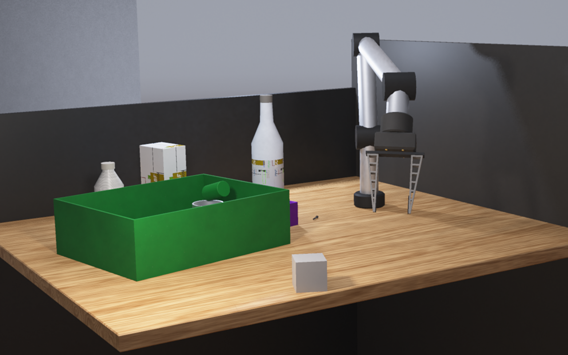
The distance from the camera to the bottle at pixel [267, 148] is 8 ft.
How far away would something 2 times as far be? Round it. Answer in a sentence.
That would be 16 ft.

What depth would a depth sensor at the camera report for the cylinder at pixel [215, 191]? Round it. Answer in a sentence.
The camera is 7 ft from the cylinder at pixel [215, 191].

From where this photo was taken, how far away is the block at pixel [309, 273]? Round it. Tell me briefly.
6 ft.

